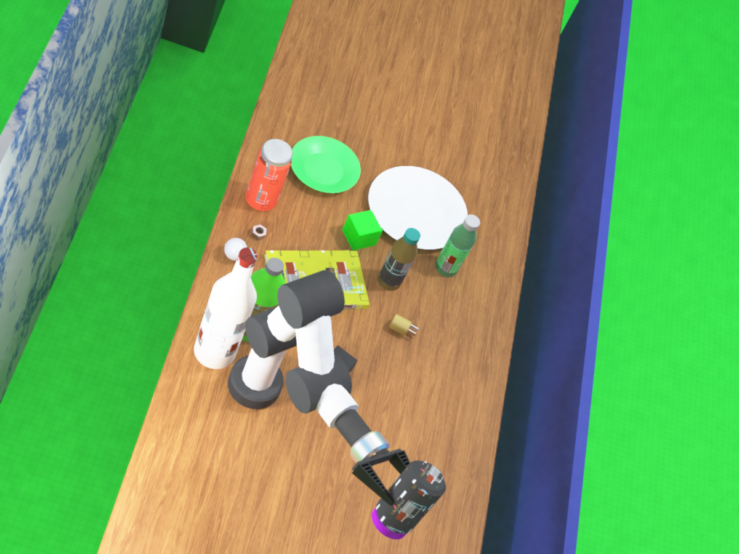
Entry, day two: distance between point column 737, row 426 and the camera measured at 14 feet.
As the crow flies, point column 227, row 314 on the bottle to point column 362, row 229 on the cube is 1.8 feet.
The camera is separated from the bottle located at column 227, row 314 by 8.7 feet.
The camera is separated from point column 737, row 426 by 14 feet.
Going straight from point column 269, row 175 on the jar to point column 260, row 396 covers 1.8 feet.
